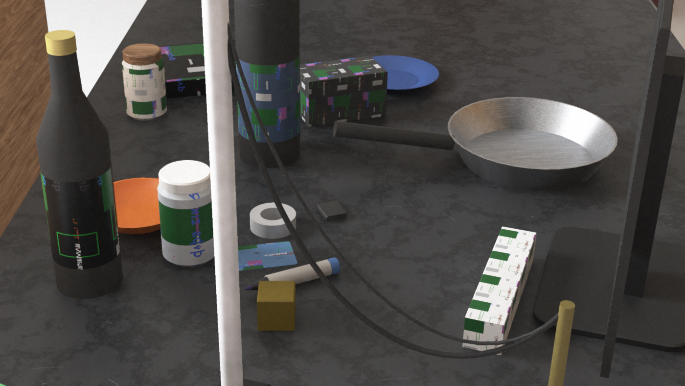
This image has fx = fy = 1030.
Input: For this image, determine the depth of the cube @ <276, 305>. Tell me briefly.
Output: Approximately 1106 millimeters.
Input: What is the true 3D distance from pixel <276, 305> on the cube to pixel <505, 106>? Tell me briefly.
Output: Looks like 623 millimeters.
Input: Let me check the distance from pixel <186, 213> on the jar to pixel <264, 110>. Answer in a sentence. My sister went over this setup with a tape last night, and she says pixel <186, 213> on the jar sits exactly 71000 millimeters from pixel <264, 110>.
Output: It looks closer to 274 millimeters, so I'd double-check that 71000 millimeters.
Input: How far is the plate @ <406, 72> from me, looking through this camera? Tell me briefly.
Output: Approximately 1768 millimeters.
